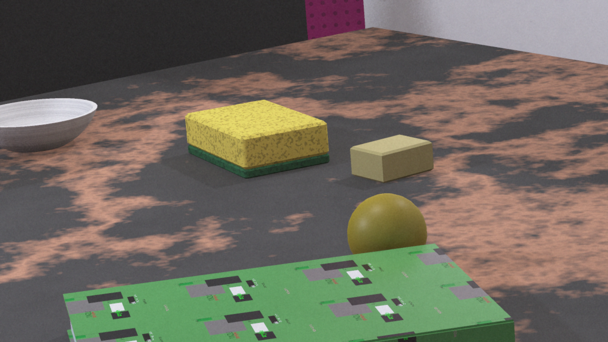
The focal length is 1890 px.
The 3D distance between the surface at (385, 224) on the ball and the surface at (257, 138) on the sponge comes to 10 in.
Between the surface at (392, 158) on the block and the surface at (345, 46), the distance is 19 in.
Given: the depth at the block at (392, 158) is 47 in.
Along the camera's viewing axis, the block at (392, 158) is 47 in out.
